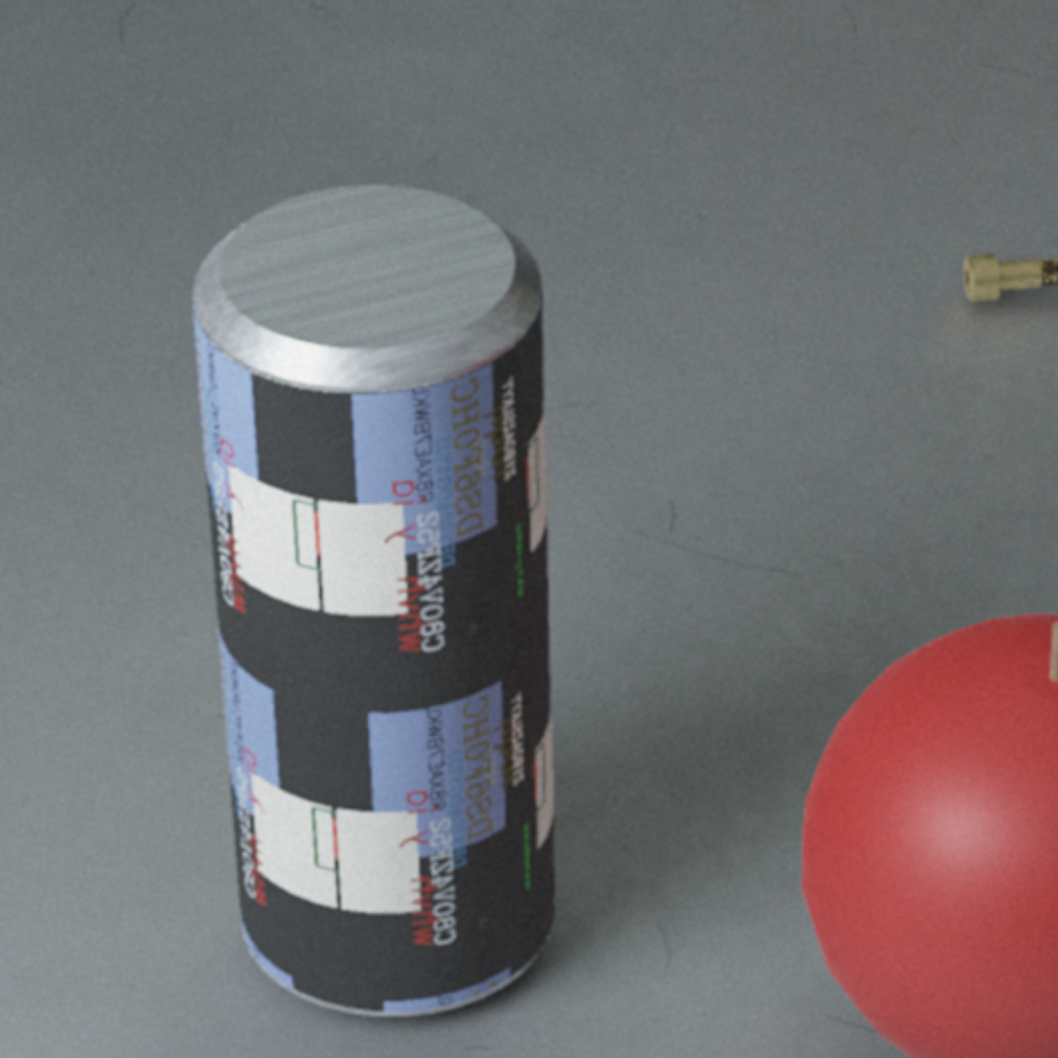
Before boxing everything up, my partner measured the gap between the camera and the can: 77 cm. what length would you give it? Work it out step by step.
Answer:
Depth ≈ 77.0 cm (from the question)
Edges: (365, 185), (386, 1016)
Apparent size = √((386 - 365)² + (1016 - 185)²) = 831 px
Focal length ≈ 4840 px
Real size = depth · apparent size / focal length = 77.0 · 831 / 4840 = 13.2 cm
